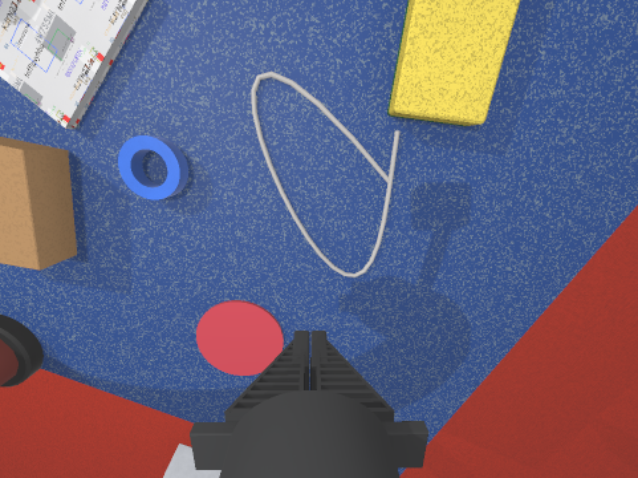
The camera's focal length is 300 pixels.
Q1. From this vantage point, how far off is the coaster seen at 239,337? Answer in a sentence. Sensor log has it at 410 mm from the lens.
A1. The camera sees the coaster seen at 239,337 at a depth of 410 mm.

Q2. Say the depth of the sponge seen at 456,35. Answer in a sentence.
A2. The distance from the camera to the sponge seen at 456,35 is 294 mm.

